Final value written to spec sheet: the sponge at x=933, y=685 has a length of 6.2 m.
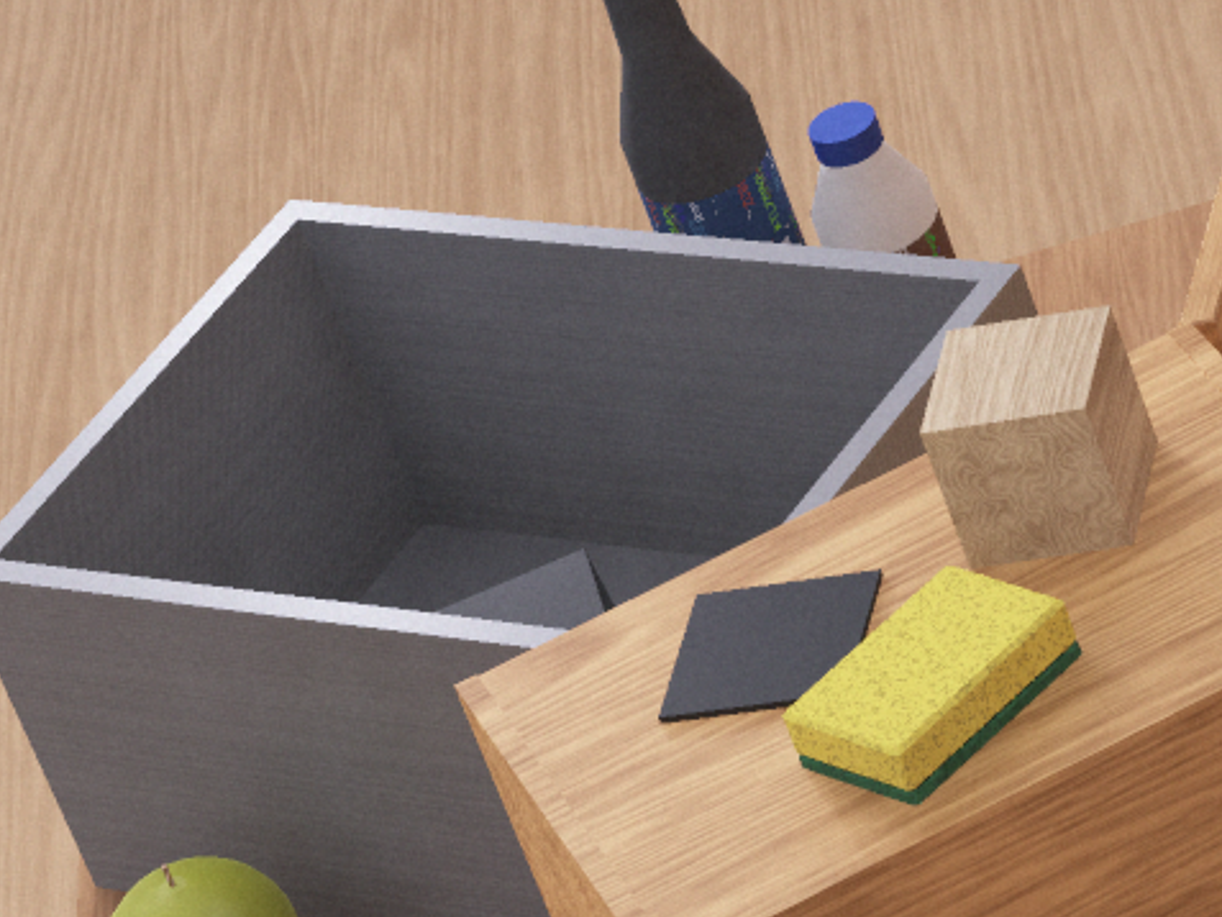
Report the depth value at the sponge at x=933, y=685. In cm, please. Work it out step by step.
6.2 m can't be right, so I'll go by the picture.
Physical size ≈ 9.8 cm
Edges: (830, 778), (1035, 592)
Size in pixels = √((1035 − 830)² + (778 − 592)²) = 277 px
Focal length ≈ 8540 px
Distance = focal length × physical size / size in pixels = 8540 × 9.8 / 277 = 302.1 cm
